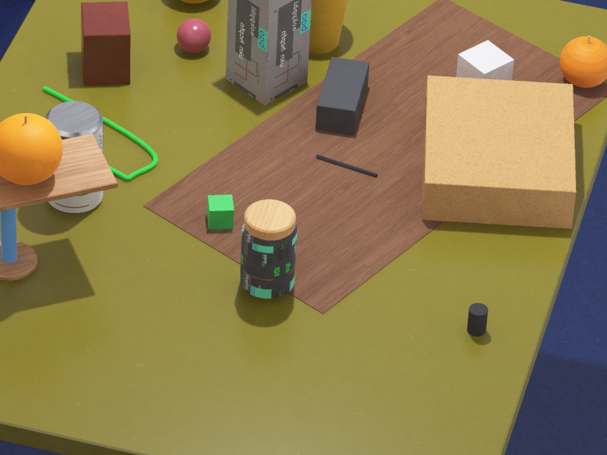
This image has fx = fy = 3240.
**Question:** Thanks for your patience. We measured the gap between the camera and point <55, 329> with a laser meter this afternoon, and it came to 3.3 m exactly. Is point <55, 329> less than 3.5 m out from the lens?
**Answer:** yes

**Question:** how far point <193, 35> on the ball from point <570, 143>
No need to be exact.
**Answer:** roughly 0.5 m

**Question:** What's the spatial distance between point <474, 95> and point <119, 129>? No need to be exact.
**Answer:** roughly 0.4 m

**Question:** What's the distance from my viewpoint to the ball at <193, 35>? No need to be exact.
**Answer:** roughly 3.6 m

